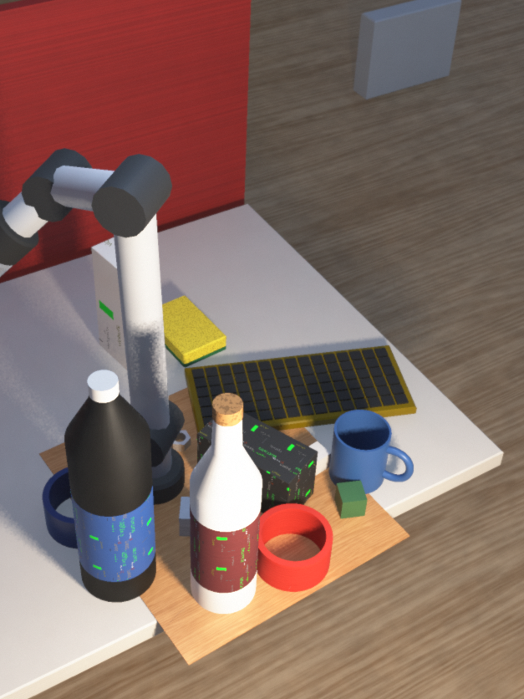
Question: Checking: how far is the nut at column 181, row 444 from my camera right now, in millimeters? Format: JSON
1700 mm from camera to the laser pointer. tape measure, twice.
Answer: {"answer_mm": 1380}

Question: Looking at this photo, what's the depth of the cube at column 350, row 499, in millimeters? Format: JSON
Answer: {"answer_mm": 1301}

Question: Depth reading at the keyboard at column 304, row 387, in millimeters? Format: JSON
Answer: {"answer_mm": 1463}

